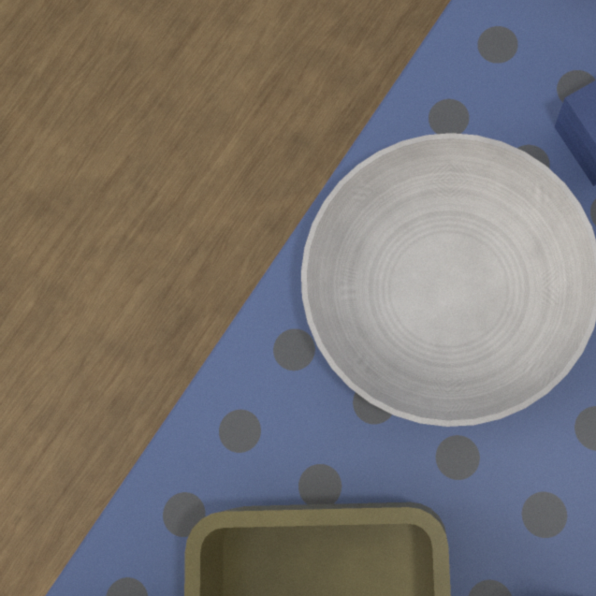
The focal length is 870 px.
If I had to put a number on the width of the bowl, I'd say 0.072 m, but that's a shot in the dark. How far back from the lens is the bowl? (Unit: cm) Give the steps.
Real size ≈ 15.7 cm
Edges: (318, 212), (585, 346)
Apparent size = sqrt((585 - 318)^2 + (346 - 212)^2) = 299 px
Depth = focal length * real size / apparent size = 870 * 15.7 / 299 = 45.7 cm
